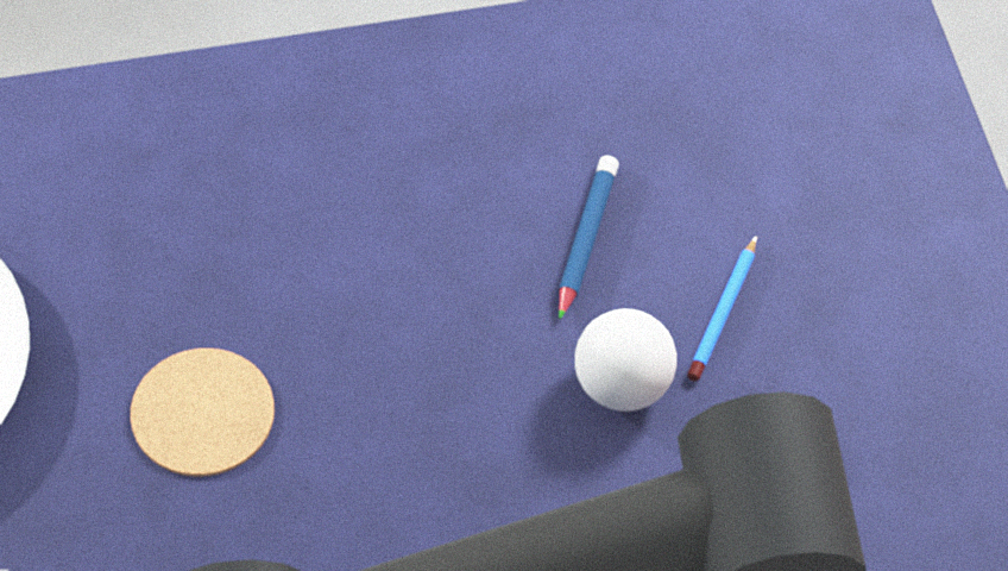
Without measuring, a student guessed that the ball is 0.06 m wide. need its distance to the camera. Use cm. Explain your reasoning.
Actual size: about 6.5 cm
Opposite edges: (575, 360), (675, 360)
Apparent size = 675 - 575 = 100 px
Focal length: about 2170 px
Depth = focal length * actual size / apparent size = 2170 * 6.5 / 100 = 141.1 cm
